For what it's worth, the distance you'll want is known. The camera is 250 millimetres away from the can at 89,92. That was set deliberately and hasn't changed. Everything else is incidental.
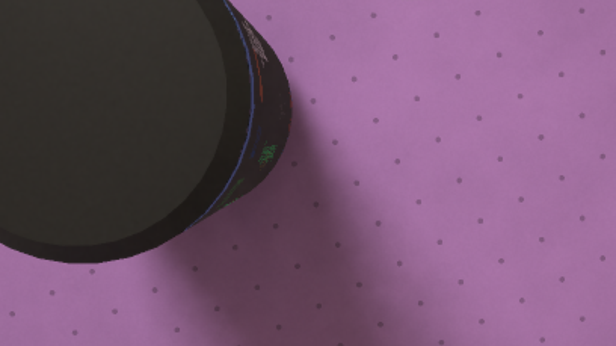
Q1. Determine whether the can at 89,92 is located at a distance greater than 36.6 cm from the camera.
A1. no

